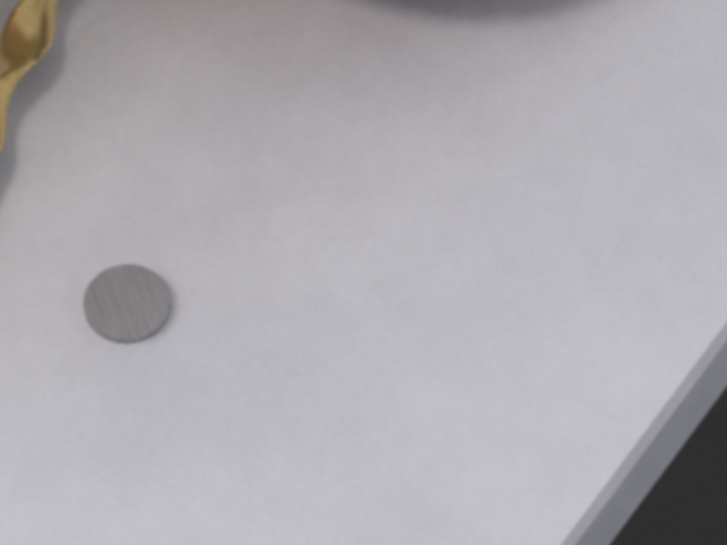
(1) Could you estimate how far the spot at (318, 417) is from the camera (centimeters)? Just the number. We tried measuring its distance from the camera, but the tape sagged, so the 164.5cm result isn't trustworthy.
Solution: 92.3
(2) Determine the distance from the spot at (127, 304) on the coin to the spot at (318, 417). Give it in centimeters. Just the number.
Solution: 4.8
